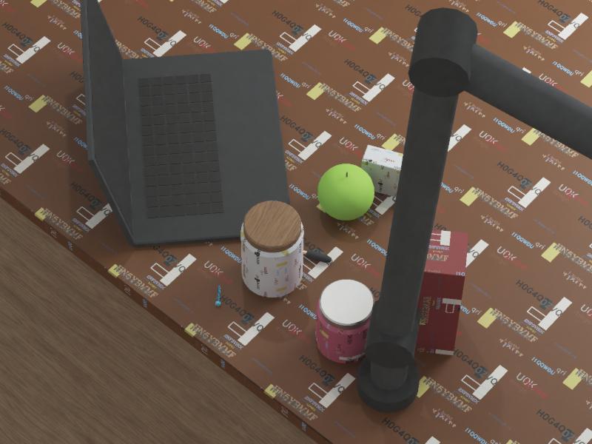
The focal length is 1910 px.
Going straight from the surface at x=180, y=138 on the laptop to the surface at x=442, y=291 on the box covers 0.54 m.
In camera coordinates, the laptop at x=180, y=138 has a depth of 2.87 m.
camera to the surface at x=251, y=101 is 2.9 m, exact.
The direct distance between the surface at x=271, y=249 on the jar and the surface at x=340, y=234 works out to 0.19 m.
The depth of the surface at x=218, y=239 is 2.76 m.
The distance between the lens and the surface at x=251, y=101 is 2.9 m.
